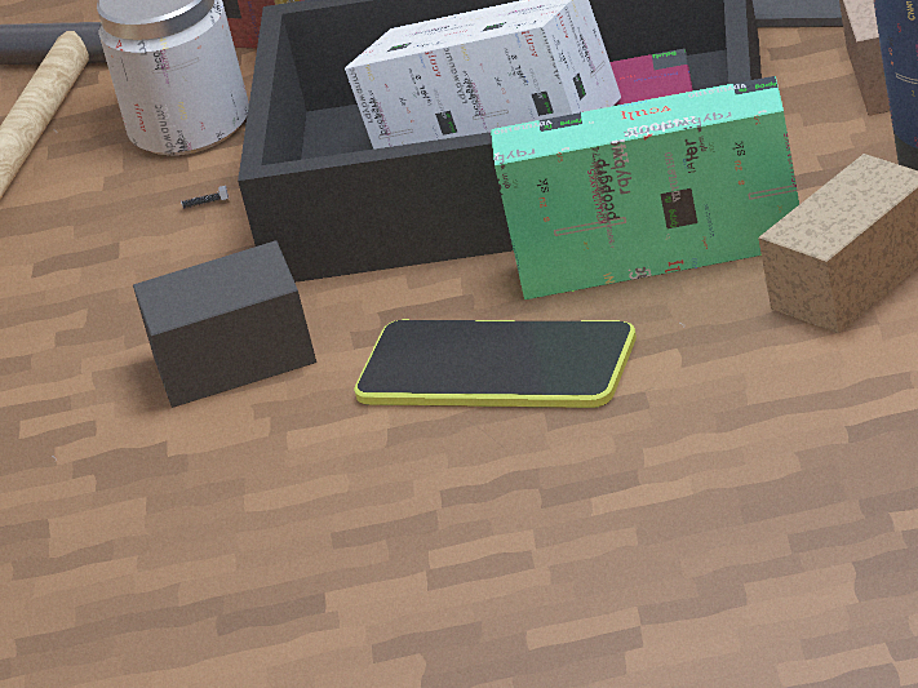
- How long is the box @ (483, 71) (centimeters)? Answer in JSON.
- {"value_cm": 15}
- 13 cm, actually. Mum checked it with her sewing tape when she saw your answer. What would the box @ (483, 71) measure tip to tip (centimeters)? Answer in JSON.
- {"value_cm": 13}
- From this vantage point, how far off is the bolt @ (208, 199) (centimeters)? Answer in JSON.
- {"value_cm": 198}
